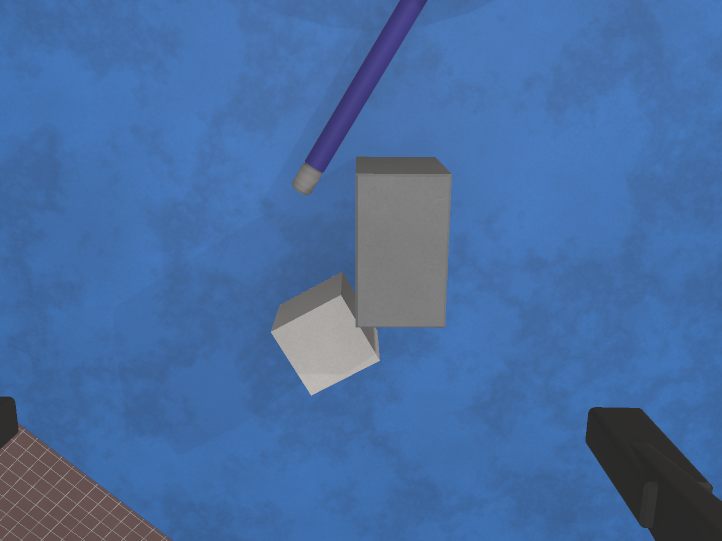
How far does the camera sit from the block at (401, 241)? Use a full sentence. The distance from the camera to the block at (401, 241) is 19.5 cm.
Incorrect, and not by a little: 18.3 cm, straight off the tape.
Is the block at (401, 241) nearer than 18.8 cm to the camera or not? Yep
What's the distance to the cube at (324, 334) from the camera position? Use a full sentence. The cube at (324, 334) is at a depth of 20.7 cm.
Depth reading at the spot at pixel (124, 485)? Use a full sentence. The spot at pixel (124, 485) sits 25.2 cm from the camera.
